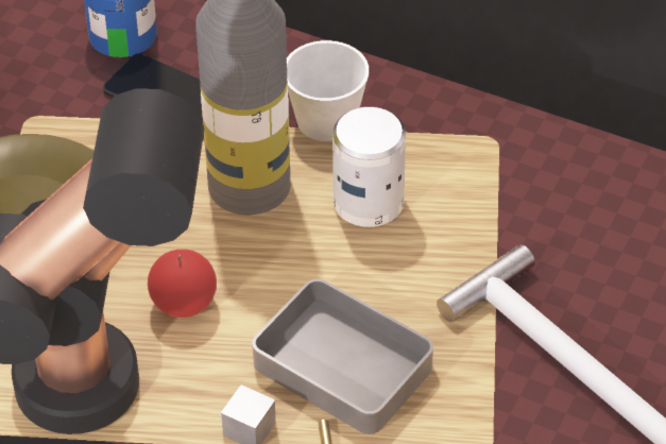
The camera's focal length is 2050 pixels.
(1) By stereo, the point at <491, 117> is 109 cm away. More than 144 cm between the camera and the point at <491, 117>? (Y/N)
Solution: N
